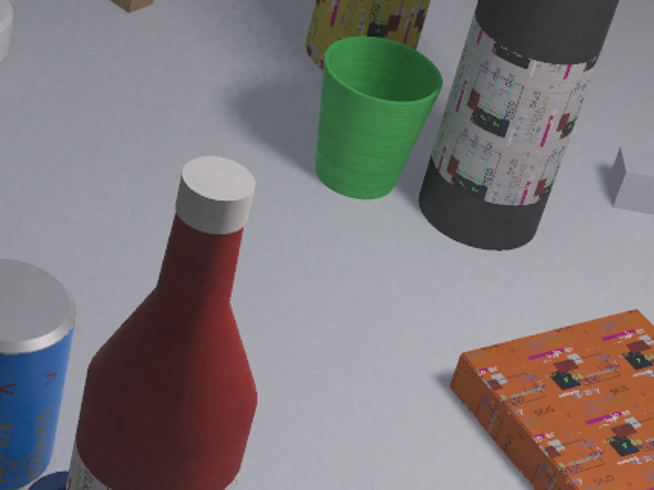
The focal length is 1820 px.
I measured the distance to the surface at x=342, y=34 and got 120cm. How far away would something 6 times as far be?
720cm.
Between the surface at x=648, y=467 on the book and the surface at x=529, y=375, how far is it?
Approx. 8.3cm.
